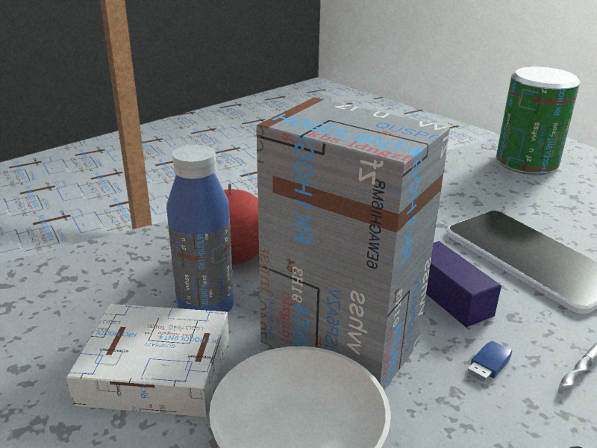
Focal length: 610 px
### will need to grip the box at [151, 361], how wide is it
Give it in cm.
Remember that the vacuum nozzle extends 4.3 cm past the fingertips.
9.4 cm

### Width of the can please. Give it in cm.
7.2 cm

